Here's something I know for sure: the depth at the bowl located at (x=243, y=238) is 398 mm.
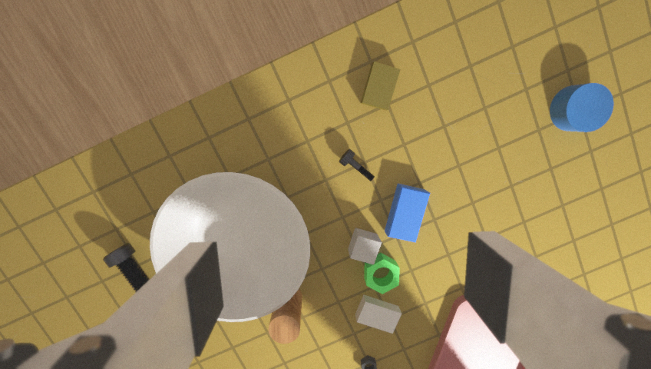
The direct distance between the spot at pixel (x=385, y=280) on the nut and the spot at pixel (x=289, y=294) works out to 121 mm.
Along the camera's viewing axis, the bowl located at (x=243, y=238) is 398 mm out.
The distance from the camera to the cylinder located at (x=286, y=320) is 353 mm.
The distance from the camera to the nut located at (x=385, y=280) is 408 mm.
